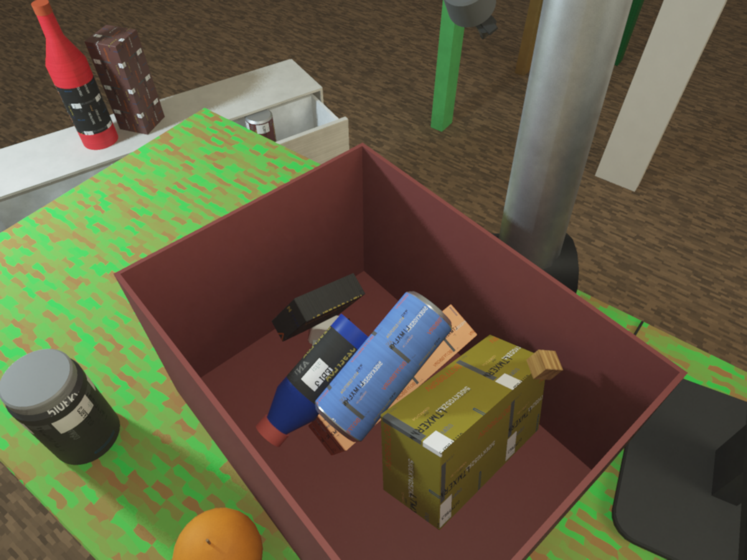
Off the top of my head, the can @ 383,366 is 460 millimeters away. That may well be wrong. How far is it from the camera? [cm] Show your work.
Real size ≈ 5.1 cm
Opposite edges: (360, 347), (406, 385)
Size in pixels = √((406 - 360)² + (385 - 347)²) = 60 px
Focal length ≈ 560 px
Depth = focal length · real size / size in pixels = 560 · 5.1 / 60 = 47.6 cm
